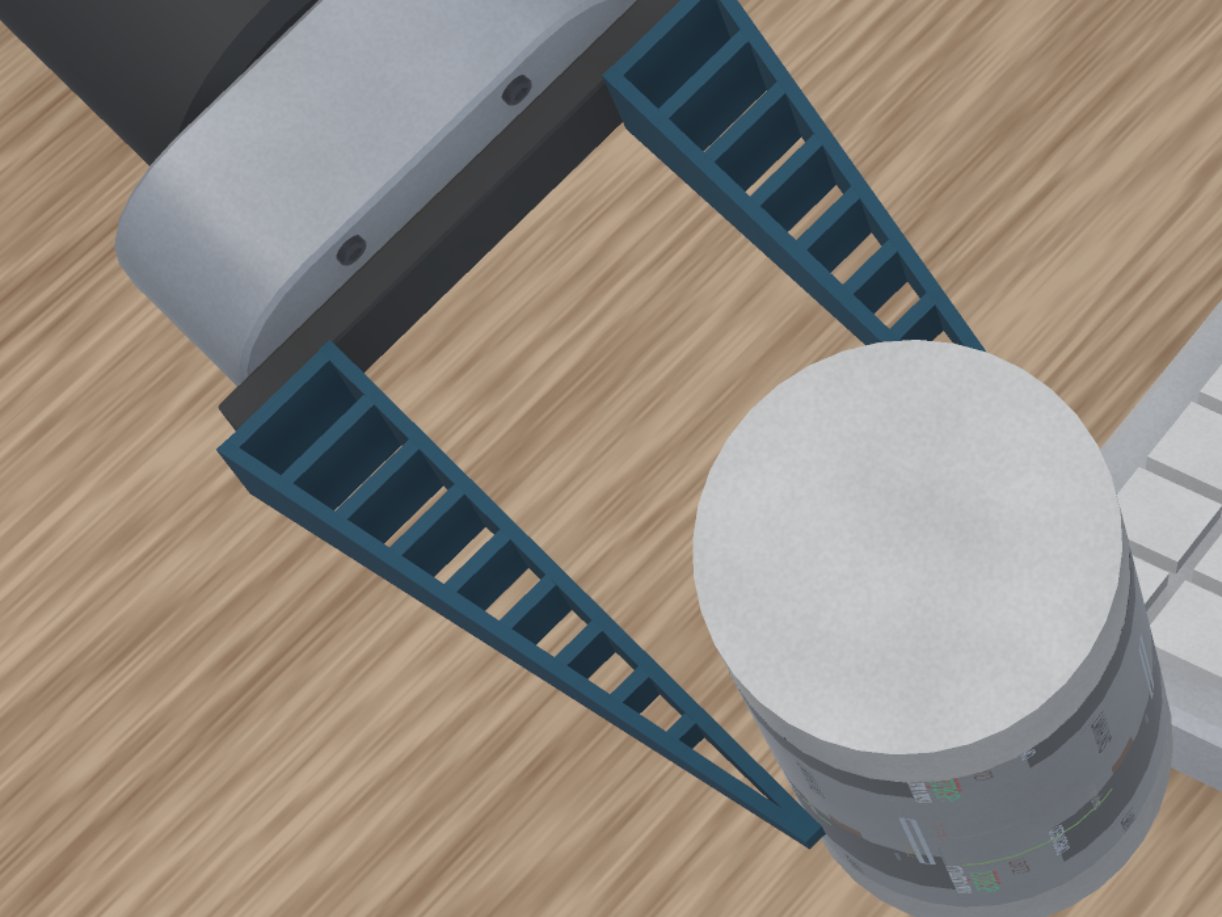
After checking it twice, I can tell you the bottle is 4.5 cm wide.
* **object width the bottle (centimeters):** 4.5
